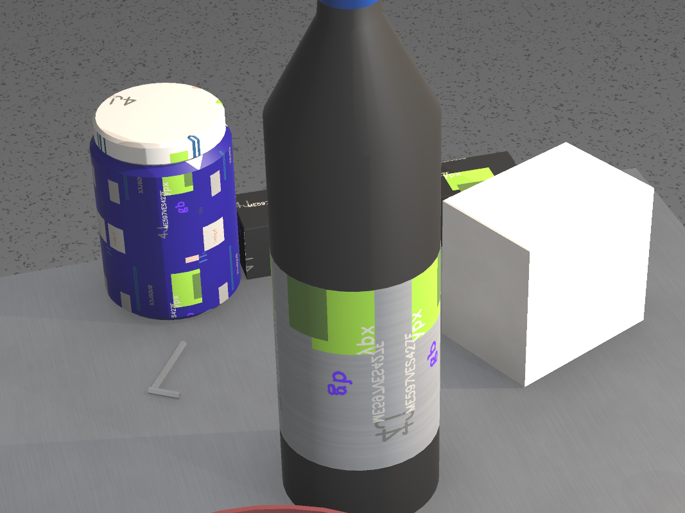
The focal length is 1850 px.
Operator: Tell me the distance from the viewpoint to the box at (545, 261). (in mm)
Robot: The depth is 1059mm.
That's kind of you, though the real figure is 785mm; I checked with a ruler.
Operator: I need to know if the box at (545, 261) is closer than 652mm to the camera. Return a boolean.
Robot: false
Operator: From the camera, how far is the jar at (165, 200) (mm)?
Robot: It's 823mm away.
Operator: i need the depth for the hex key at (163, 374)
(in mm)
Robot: It's 825mm away.
